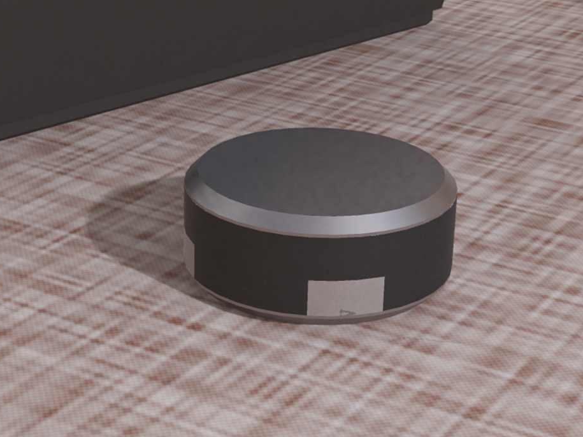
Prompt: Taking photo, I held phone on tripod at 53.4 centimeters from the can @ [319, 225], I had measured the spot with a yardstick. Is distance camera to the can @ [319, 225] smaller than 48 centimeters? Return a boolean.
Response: false

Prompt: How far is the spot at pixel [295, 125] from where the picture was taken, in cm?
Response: 74.6

